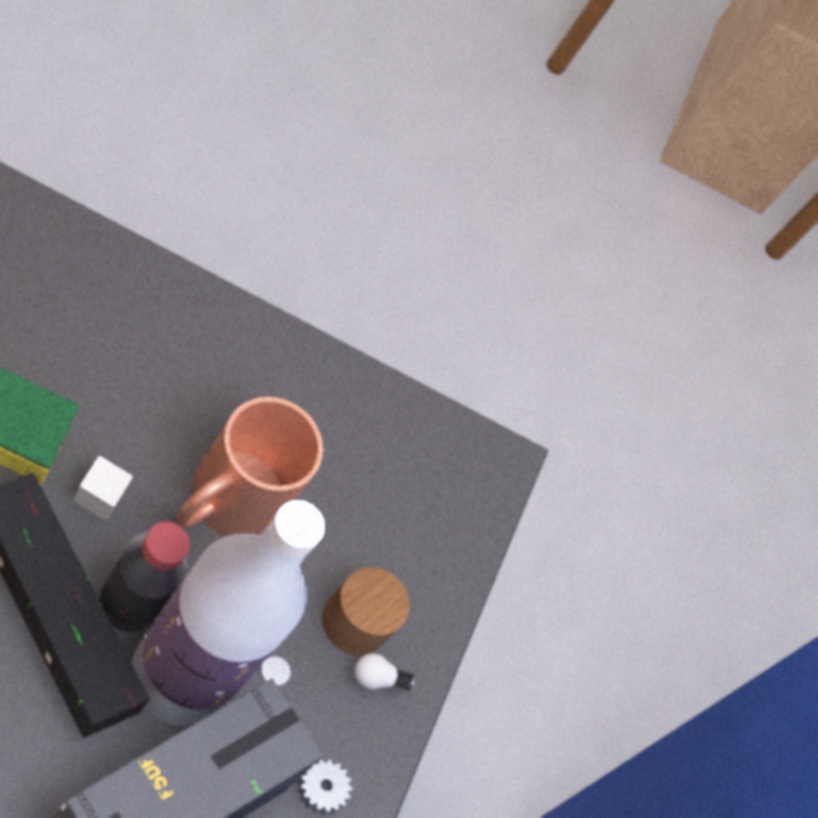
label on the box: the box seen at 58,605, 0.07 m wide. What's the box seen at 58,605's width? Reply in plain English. That's given as 0.07 m.
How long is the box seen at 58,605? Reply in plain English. It's 0.25 m long.
